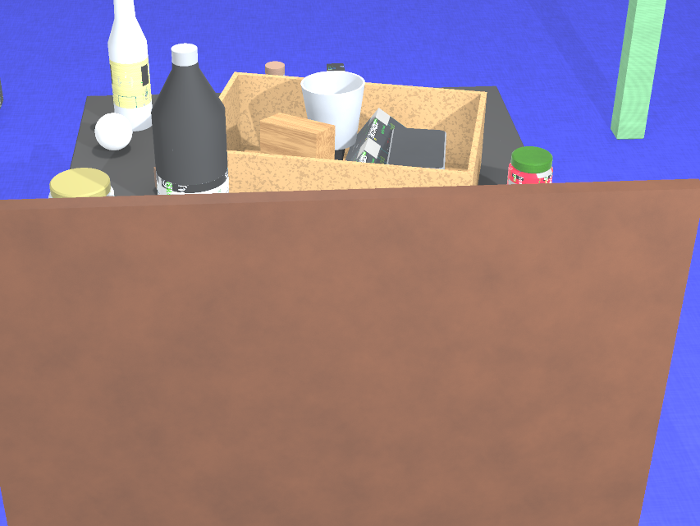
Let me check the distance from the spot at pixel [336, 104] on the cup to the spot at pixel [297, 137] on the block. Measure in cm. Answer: 8
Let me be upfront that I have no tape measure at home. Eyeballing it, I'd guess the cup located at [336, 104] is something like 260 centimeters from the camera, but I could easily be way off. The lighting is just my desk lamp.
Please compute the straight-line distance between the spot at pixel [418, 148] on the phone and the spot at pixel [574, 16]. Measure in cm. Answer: 296
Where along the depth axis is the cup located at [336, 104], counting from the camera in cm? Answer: 167
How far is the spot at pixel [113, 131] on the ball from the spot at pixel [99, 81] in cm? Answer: 215
